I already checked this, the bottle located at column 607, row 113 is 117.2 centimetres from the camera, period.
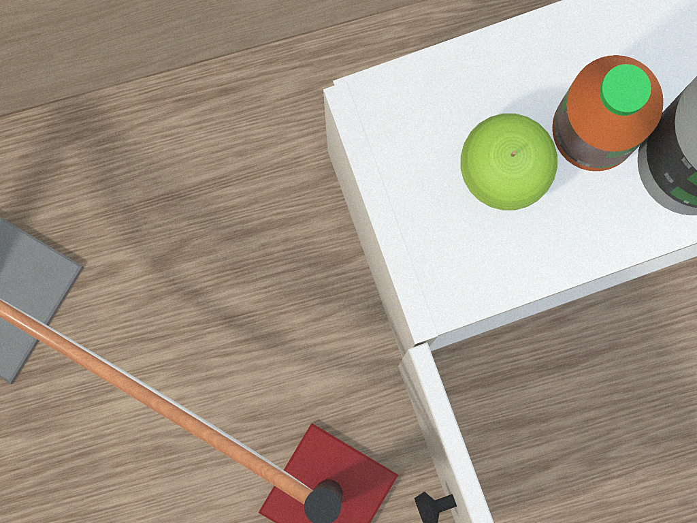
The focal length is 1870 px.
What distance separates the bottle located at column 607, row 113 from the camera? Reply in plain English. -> The bottle located at column 607, row 113 sits 117.2 centimetres from the camera.
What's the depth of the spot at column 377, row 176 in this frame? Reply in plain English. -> The range from the camera to the spot at column 377, row 176 is 129.5 centimetres.
